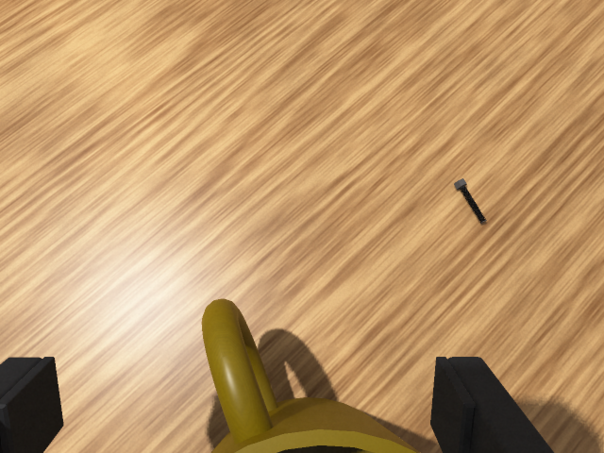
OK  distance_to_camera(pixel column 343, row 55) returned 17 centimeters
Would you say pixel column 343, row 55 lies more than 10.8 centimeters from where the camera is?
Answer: Yes.
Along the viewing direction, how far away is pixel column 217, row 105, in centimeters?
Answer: 16.3 centimeters.
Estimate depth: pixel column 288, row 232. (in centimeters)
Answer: 15 centimeters.
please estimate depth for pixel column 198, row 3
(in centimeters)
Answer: 17.5 centimeters.
